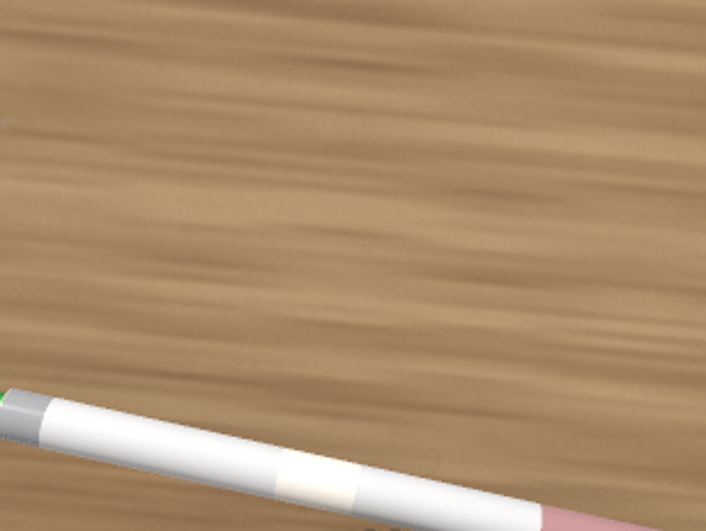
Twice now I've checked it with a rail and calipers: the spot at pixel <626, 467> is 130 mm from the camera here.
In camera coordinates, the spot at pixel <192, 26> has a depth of 120 mm.
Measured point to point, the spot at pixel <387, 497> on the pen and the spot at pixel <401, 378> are 16 mm apart.
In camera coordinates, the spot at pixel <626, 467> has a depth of 130 mm.
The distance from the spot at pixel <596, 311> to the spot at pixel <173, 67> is 64 mm.
